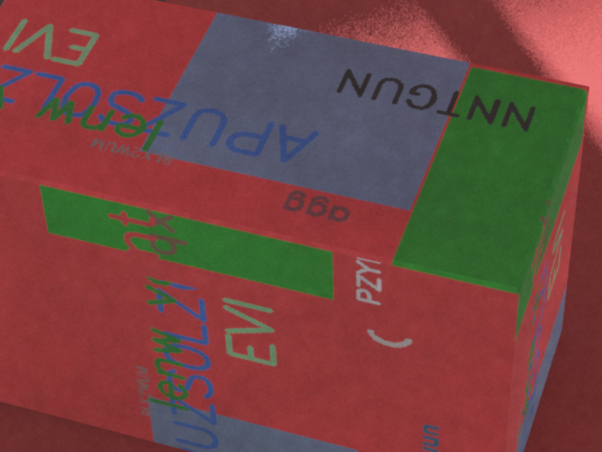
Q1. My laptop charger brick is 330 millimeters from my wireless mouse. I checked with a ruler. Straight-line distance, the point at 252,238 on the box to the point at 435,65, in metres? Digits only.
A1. 0.059

